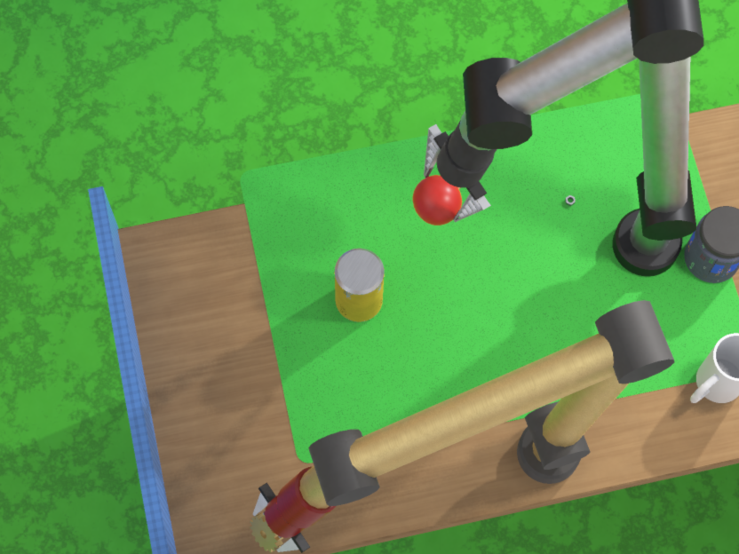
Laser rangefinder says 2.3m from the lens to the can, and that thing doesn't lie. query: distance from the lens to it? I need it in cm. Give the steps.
Depth ≈ 230.0 cm (from the question)
So the depth is 230.0 cm.
